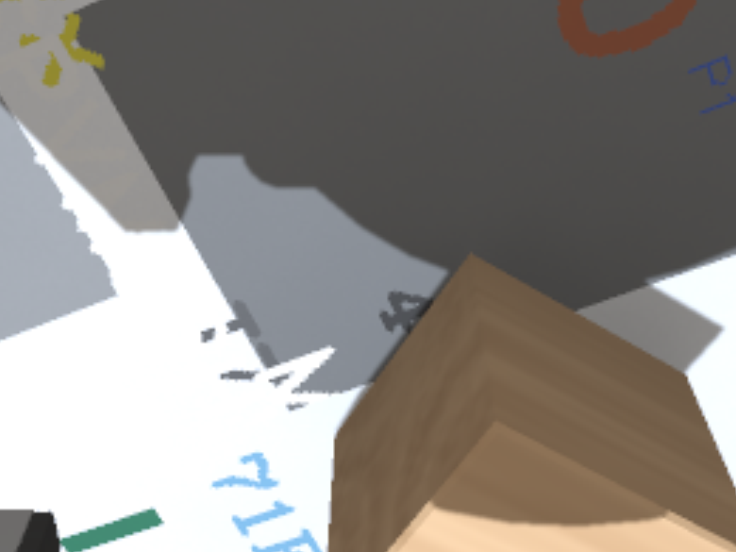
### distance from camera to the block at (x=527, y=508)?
9.9 centimeters

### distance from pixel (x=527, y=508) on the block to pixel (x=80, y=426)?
6.4 centimeters

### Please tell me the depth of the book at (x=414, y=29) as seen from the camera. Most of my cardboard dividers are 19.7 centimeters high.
11.2 centimeters

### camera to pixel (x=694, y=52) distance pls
11.2 centimeters

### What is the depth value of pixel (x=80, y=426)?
13.7 centimeters

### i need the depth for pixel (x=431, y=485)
10.1 centimeters

